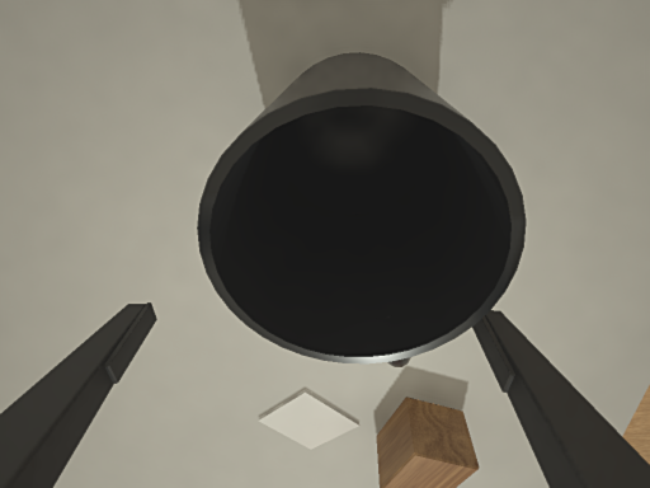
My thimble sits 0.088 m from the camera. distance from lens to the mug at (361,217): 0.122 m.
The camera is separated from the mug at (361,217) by 0.122 m.
